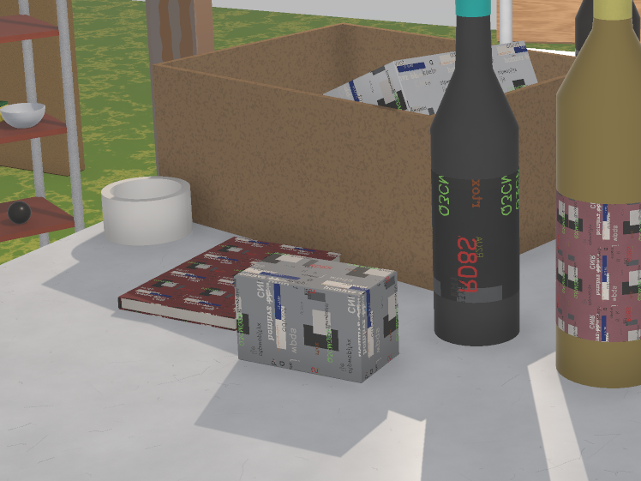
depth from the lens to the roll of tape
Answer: 1.59 m
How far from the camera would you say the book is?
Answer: 1.45 m
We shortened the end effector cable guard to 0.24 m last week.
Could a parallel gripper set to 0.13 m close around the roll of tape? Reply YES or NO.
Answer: YES
